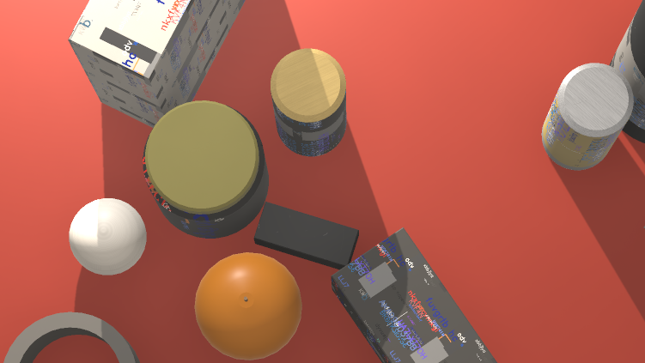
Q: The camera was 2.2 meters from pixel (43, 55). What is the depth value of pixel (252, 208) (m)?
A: approximately 2.11 meters
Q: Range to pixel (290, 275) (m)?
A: approximately 2.09 meters
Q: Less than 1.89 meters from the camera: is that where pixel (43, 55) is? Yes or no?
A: no
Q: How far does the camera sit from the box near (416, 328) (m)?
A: approximately 2.04 meters
